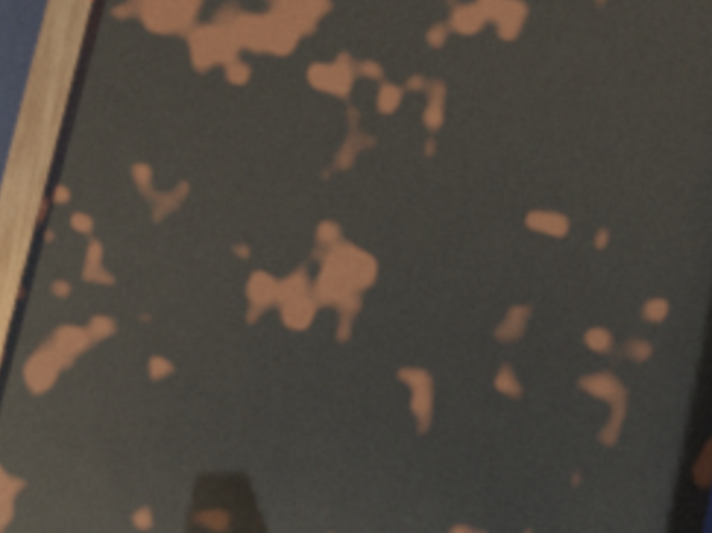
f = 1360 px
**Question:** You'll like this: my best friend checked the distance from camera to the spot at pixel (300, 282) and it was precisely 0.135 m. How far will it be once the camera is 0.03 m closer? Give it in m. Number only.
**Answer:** 0.105

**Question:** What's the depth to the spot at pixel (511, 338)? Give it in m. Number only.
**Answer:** 0.133

